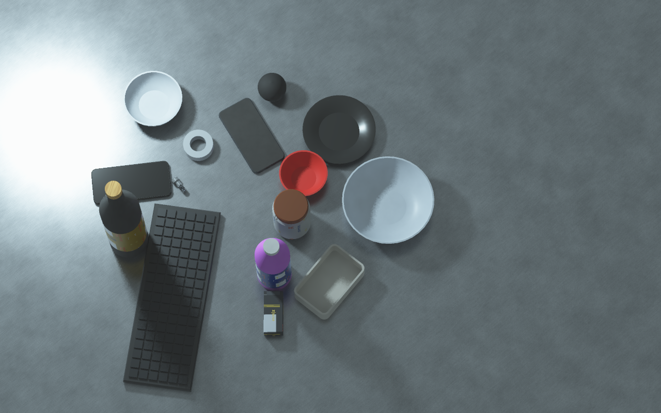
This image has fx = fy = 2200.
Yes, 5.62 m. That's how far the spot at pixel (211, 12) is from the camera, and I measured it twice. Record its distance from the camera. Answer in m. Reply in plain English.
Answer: That's given as 5.62 m.
